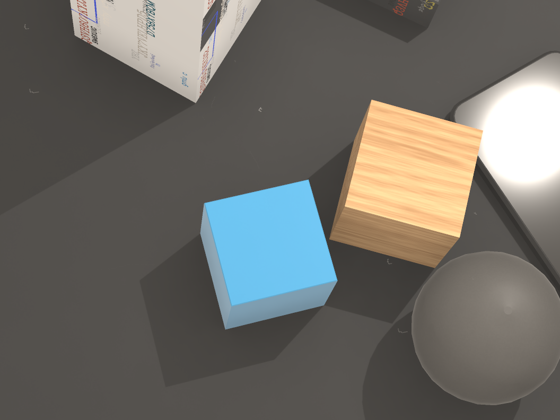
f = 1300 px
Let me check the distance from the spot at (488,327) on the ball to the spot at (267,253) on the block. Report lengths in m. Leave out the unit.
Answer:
0.098
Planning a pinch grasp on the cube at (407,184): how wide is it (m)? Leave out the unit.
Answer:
0.055
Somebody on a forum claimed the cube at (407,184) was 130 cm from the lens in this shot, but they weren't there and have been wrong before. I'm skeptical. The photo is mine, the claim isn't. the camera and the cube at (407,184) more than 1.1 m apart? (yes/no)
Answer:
no
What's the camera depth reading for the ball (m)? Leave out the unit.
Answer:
0.532
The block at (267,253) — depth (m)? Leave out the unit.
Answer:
0.549
